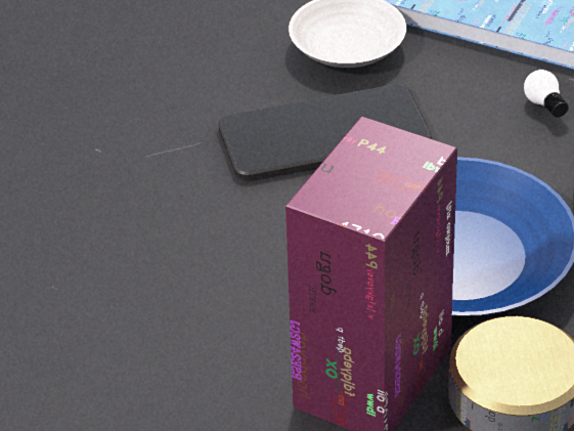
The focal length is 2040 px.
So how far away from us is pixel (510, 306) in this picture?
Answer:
1.32 m
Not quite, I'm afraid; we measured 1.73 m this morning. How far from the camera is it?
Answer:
1.73 m
